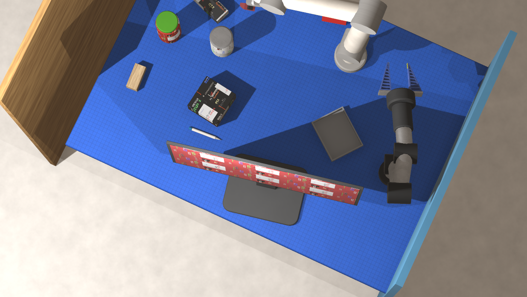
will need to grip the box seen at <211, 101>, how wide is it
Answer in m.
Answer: 0.1
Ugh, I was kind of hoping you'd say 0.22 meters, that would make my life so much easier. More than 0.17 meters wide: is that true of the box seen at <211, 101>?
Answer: No
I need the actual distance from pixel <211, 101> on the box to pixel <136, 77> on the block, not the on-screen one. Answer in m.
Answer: 0.23
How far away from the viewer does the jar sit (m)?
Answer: 4.77
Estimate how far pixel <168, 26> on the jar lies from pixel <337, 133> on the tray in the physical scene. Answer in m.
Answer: 0.57
